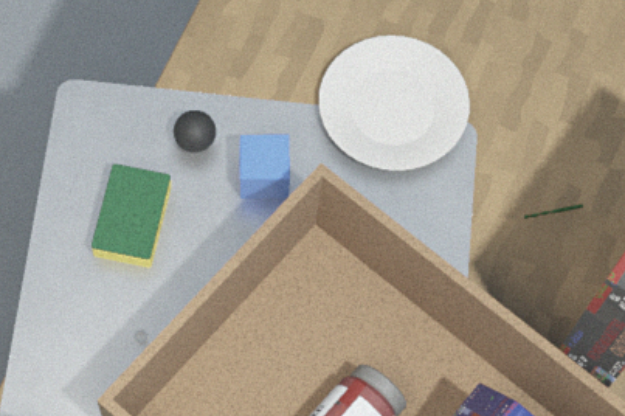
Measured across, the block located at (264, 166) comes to 0.05 m.
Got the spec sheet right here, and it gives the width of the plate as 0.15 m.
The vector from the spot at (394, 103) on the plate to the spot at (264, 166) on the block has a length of 0.17 m.
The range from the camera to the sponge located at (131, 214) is 1.5 m.
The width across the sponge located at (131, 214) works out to 0.06 m.
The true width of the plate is 0.15 m.
